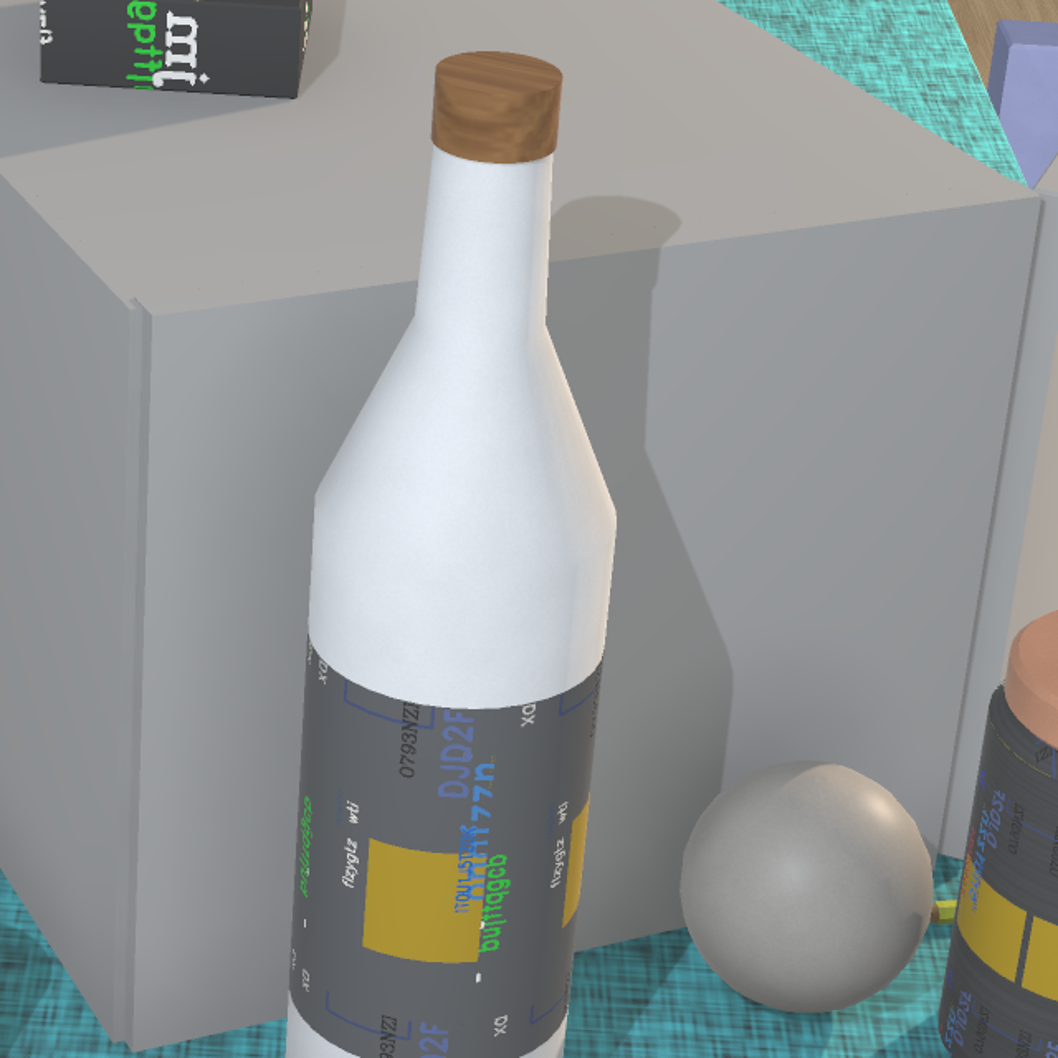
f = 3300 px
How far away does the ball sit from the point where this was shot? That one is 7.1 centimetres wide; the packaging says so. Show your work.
True span ≈ 7.1 cm, as given
Opposite edges: (717, 796), (897, 976)
Span in the image = √((897 - 717)² + (976 - 796)²) = 255 px
Depth = focal length × true span / span in the image = 3300 × 7.1 / 255 = 91.9 cm
